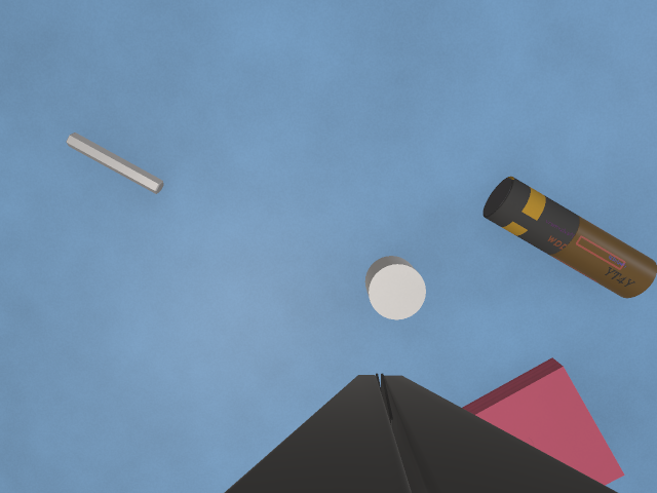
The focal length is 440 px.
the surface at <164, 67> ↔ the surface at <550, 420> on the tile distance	8.3 inches
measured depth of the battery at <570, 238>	6.4 inches
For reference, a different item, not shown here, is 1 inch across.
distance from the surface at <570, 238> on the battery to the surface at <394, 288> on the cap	2.6 inches
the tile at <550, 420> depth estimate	7.2 inches
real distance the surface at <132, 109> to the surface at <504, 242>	6.3 inches
